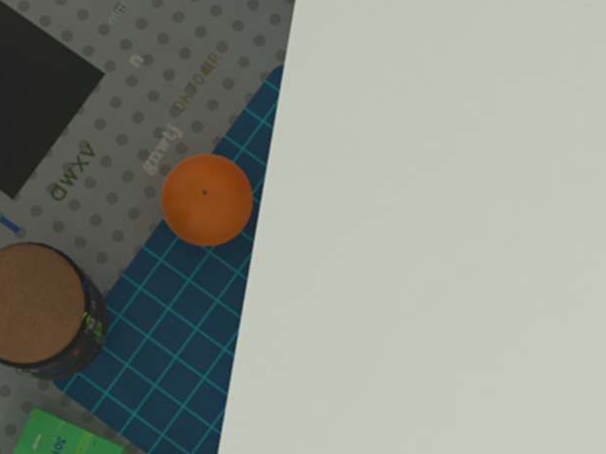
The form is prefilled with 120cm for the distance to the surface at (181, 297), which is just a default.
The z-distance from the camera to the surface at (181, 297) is 133.6cm.
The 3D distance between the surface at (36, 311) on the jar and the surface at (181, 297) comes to 17.4cm.
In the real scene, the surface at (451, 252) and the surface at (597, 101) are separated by 7.7cm, point to point.
